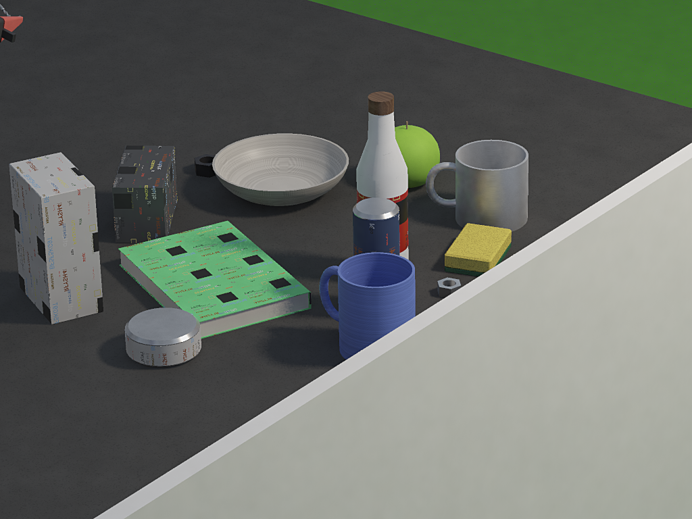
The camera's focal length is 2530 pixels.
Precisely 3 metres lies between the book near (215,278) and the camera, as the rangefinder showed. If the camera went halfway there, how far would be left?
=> 1.5 metres
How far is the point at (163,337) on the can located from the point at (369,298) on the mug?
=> 0.24 metres
